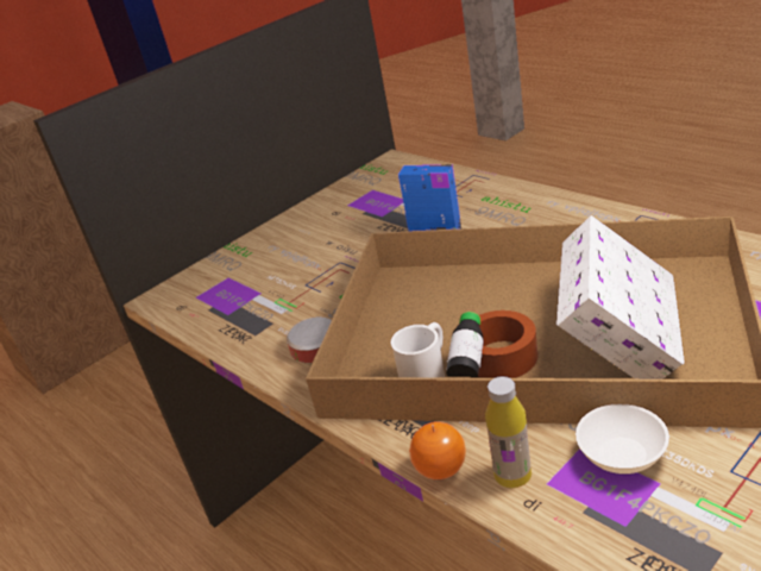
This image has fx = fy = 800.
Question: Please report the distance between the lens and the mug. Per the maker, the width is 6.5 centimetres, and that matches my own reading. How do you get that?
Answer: Physical size = 6.5 cm (from the question)
Endpoints: (394, 353), (440, 350)
Size in pixels = √((440 − 394)² + (353 − 350)²) = 46 px
Depth = focal length × physical size / size in pixels = 800 × 6.5 / 46 = 113.0 cm
